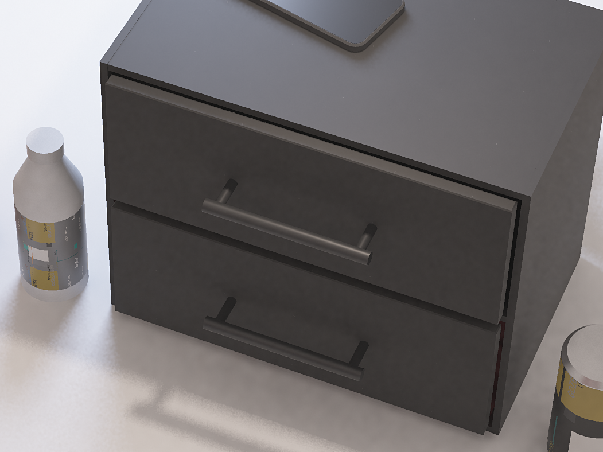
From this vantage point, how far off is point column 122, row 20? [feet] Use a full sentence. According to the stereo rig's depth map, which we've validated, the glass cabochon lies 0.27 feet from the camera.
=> The z-distance from the camera to point column 122, row 20 is 8 feet.
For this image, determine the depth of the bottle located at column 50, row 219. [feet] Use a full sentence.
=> The camera is separated from the bottle located at column 50, row 219 by 6 feet.
